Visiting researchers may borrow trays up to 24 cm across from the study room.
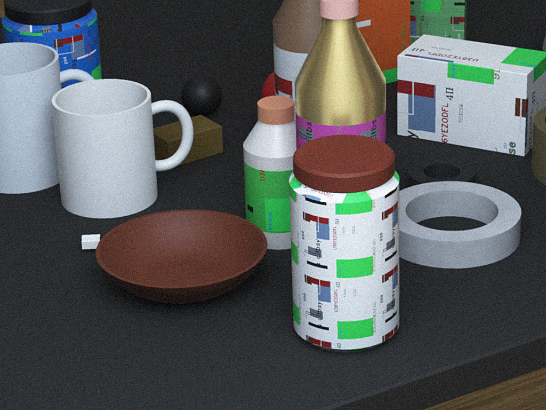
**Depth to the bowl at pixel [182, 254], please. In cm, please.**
About 136.5 cm

